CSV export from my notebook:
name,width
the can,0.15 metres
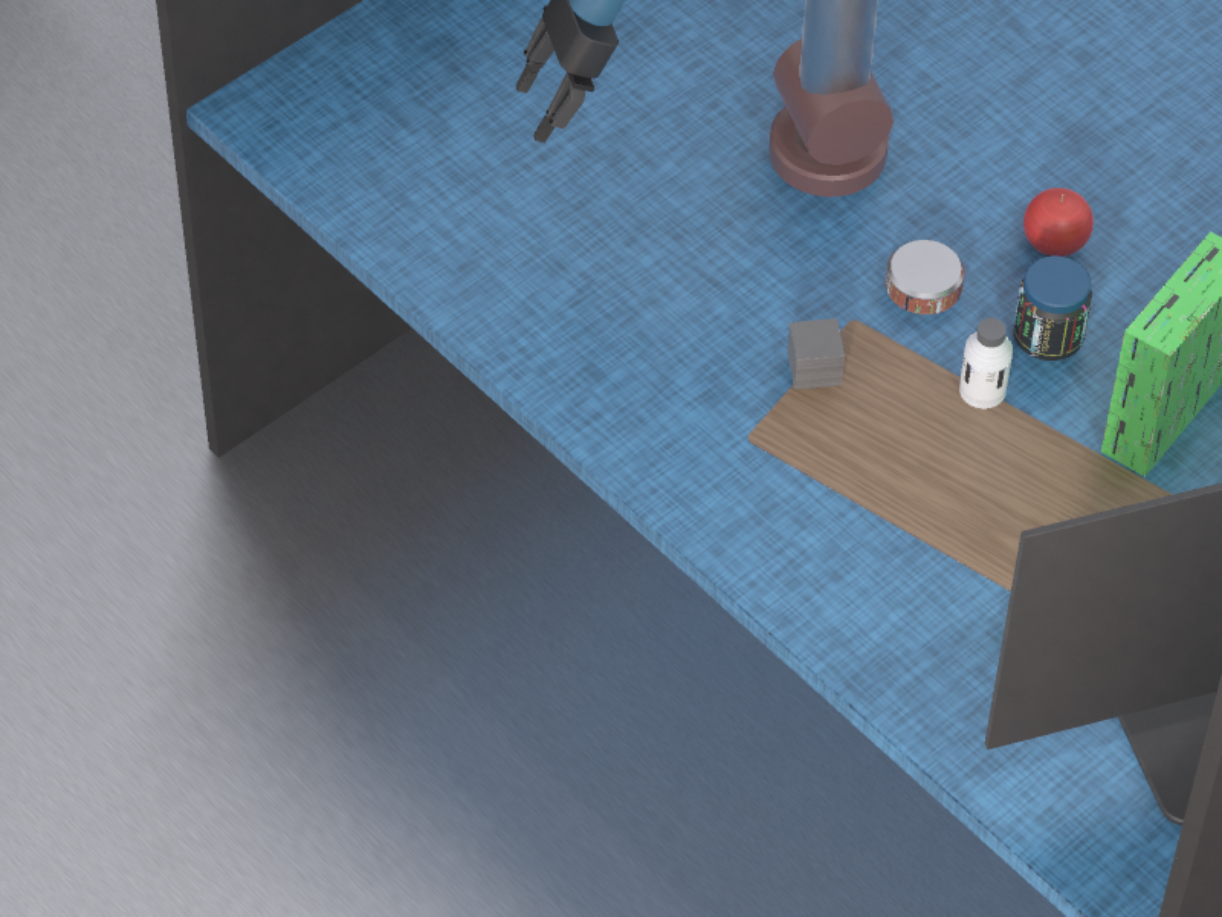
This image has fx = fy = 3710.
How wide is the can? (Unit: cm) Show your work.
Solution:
Actual size ≈ 15.0 cm (your figure)
Answer: 15.0 cm
